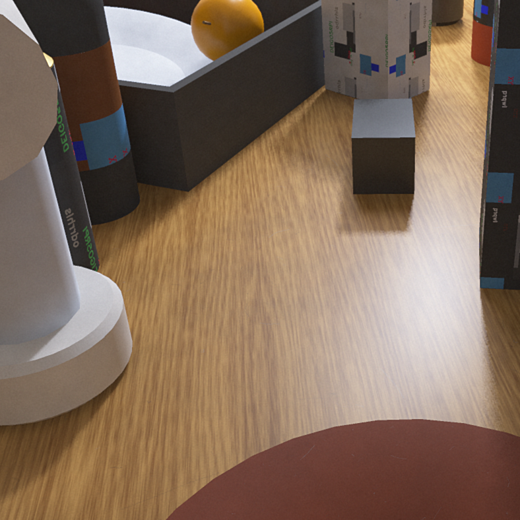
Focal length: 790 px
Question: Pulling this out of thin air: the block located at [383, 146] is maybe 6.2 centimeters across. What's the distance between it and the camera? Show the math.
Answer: Real size ≈ 4.3 cm
Endpoints: (352, 146), (414, 146)
Size in pixels = 414 − 352 = 62 px
Distance = focal length × real size / size in pixels = 790 × 4.3 / 62 = 54.8 cm
